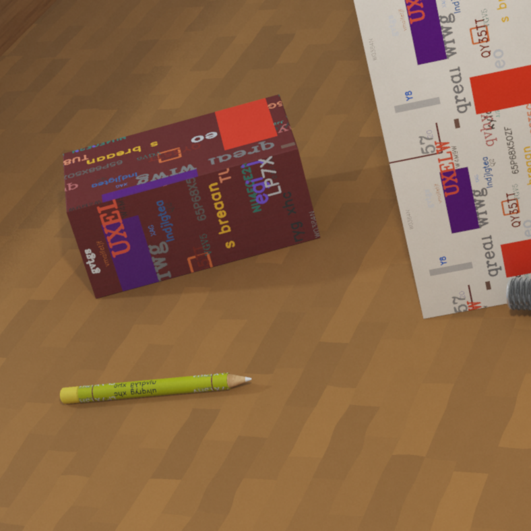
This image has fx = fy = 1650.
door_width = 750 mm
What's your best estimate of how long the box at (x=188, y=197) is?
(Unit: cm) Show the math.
Distance from the camera ≈ 107.8 cm
Edge pixels: (71, 228), (302, 165)
Size in the image = √((302 - 71)² + (228 - 165)²) = 239 px
Real size = distance from the camera × size in the image / focal length = 107.8 × 239 / 1650 = 15.6 cm
